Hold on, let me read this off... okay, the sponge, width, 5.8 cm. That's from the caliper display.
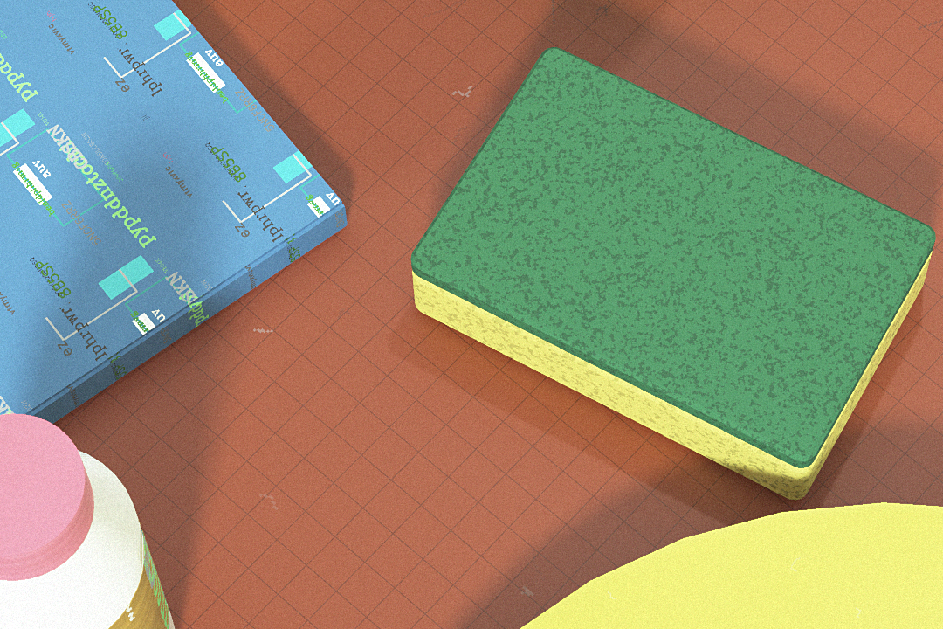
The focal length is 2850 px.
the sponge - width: 5.8 cm.
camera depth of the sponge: 53.4 cm.
